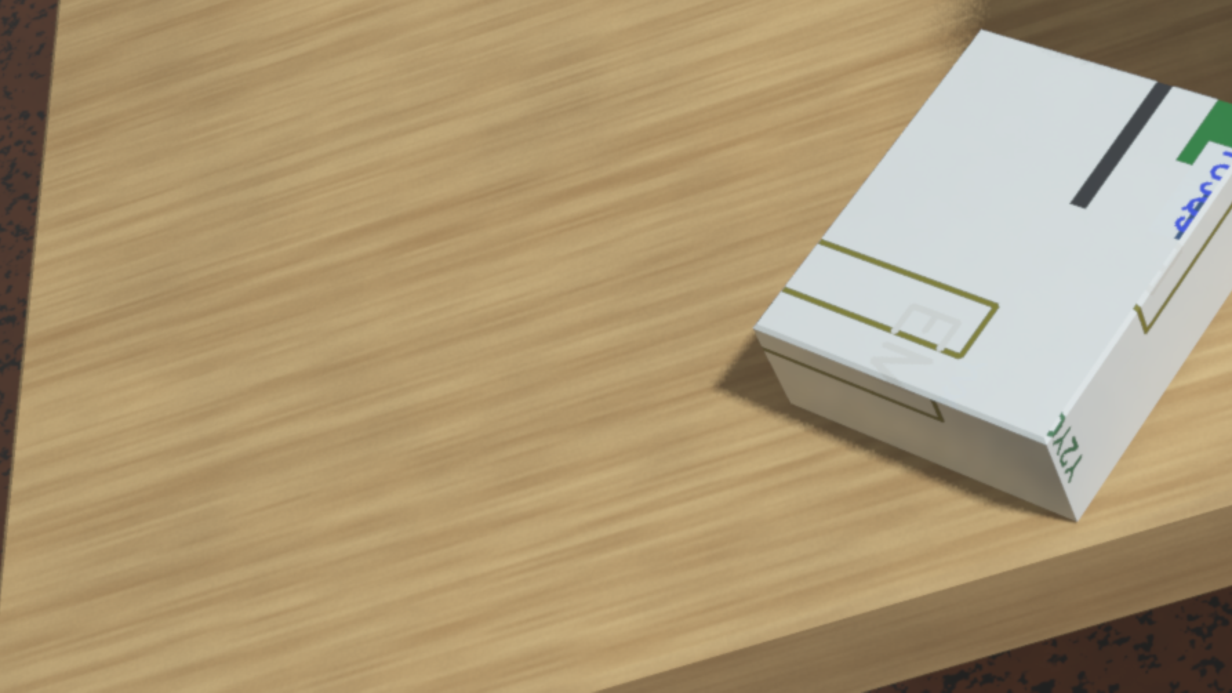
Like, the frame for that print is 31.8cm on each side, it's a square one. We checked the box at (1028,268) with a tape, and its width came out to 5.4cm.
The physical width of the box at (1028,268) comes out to 5.4cm.
